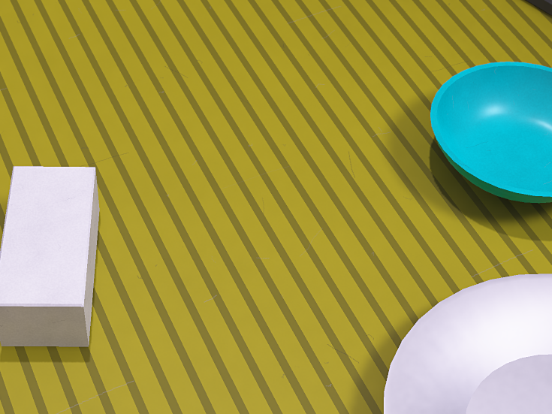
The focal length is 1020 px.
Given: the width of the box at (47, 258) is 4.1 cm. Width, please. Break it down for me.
Physical span = 4.1 cm (given)
So the width is 4.1 cm.
